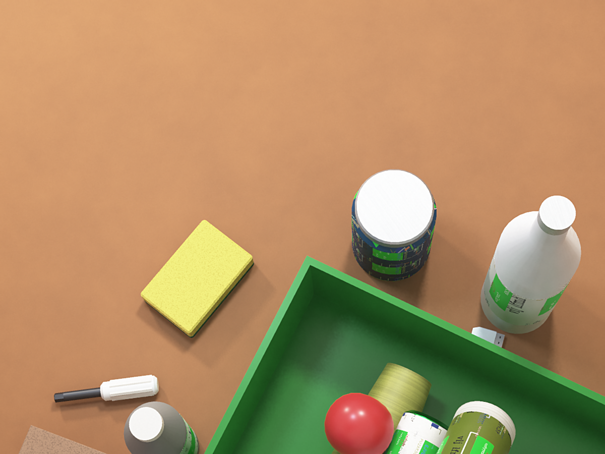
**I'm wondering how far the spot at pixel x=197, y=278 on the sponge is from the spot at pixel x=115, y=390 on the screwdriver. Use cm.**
14.4

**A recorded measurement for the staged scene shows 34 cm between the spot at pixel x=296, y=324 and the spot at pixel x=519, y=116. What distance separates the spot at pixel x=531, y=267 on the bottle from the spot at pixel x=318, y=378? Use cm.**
29.5

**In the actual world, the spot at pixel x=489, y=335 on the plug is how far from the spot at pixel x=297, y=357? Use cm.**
20.1

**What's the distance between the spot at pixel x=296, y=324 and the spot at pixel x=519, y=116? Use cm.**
34

